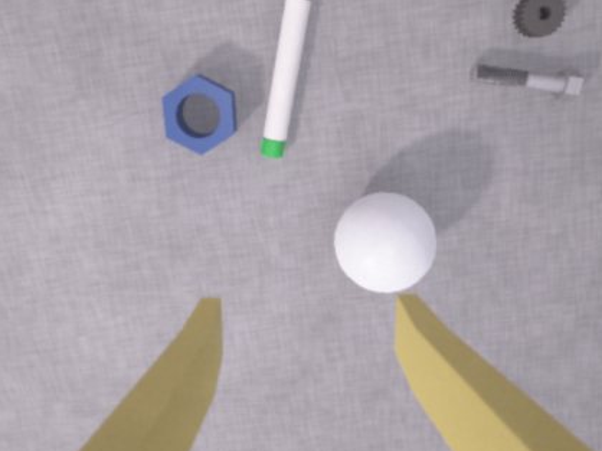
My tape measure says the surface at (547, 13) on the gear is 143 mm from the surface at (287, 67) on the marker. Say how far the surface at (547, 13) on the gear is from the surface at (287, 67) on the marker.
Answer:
143 mm
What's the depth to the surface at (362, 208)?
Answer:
283 mm
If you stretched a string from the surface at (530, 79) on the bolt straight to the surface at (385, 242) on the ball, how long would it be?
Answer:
123 mm
